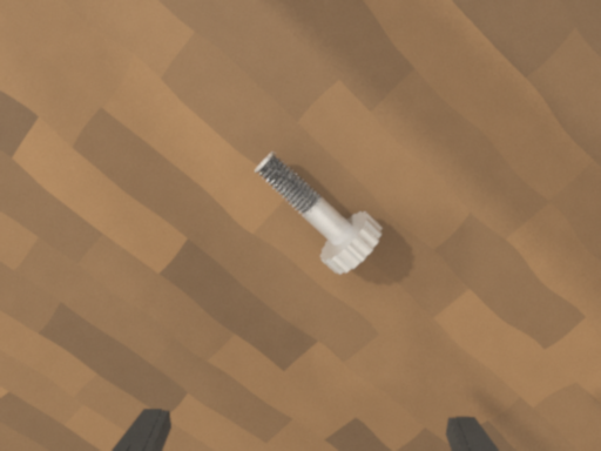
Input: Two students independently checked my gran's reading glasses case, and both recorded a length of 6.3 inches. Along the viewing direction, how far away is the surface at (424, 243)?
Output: 10.3 inches.
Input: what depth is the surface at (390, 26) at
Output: 8.6 inches.
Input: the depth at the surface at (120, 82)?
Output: 9.3 inches.
